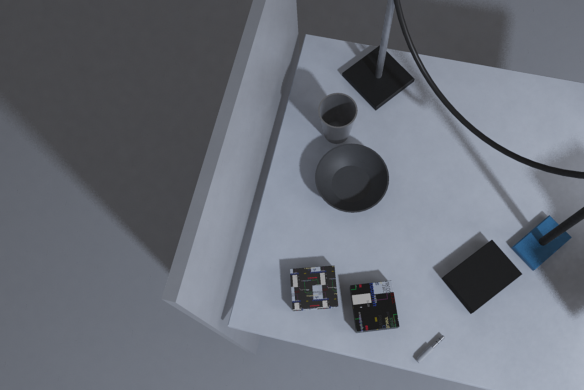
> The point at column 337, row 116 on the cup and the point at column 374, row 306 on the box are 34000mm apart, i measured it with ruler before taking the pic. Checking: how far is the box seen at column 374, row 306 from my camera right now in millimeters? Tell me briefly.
1044mm or so.
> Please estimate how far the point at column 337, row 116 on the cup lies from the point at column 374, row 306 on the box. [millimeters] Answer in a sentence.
That 34000mm doesn't fit this picture. I'd estimate 386mm.
